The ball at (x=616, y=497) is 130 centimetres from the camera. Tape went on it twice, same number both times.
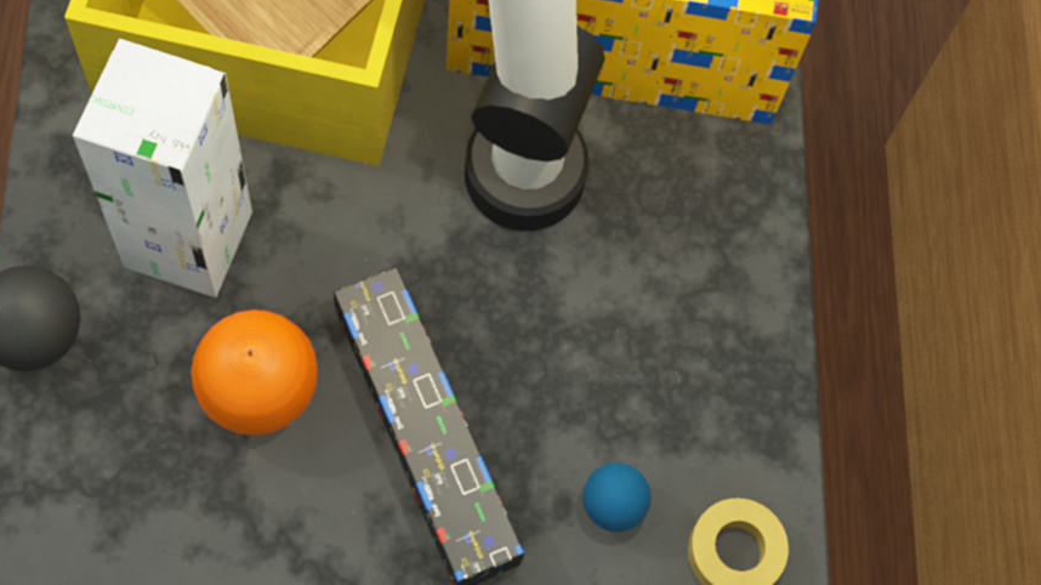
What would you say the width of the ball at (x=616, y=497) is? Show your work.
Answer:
Depth: about 130.0 cm (from the question)
Edges: (582, 497), (650, 497)
Span in pixels = 650 - 582 = 68 px
Focal length: about 1800 px
True span = depth * span in pixels / focal length = 130.0 * 68 / 1800 = 4.9 cm
